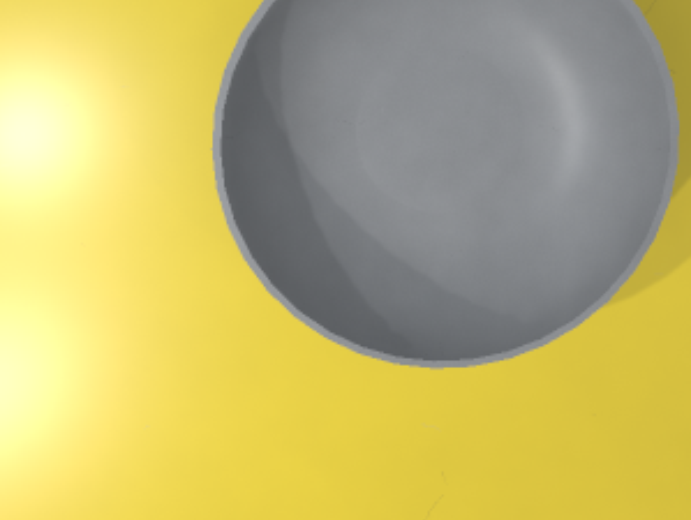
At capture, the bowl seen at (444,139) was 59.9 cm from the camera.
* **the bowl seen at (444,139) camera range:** 59.9 cm.
